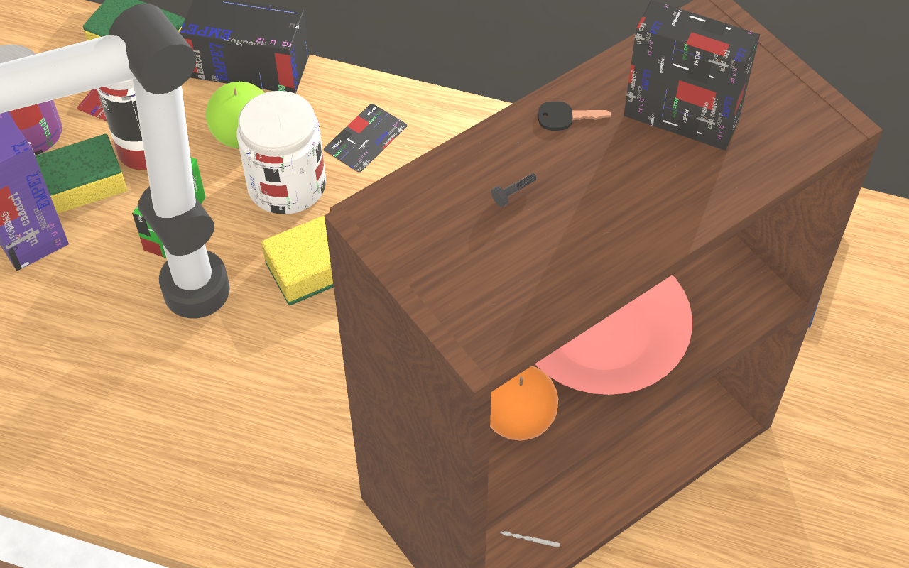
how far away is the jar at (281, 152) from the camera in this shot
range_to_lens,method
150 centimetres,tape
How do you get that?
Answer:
Distance from the camera ≈ 150.0 cm (as stated)
Answer: 150.0 cm
